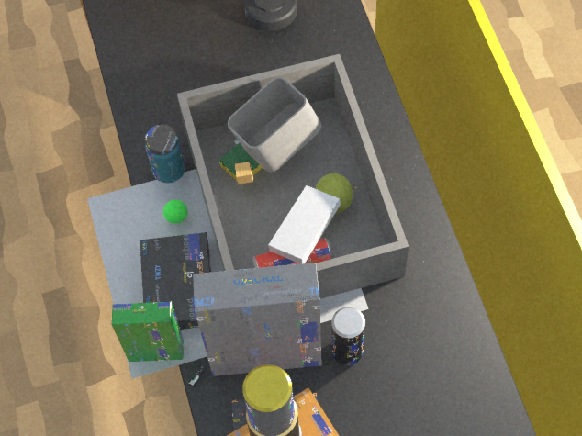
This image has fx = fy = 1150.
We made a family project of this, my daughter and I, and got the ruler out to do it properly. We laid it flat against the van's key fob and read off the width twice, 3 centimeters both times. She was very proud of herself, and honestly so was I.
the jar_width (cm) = 6
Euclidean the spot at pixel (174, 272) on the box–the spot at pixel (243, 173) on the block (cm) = 21
